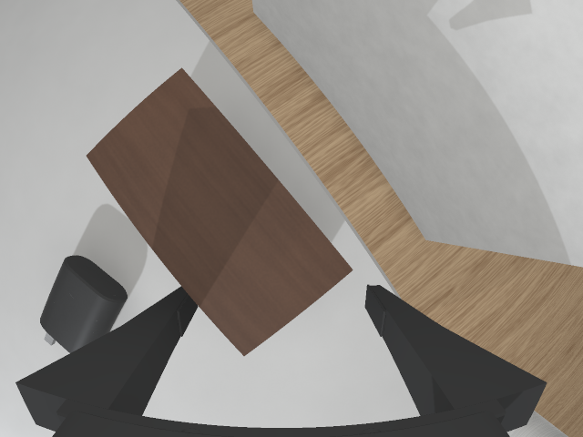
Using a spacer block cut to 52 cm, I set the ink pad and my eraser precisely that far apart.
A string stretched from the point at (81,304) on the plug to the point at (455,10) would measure 54 cm.
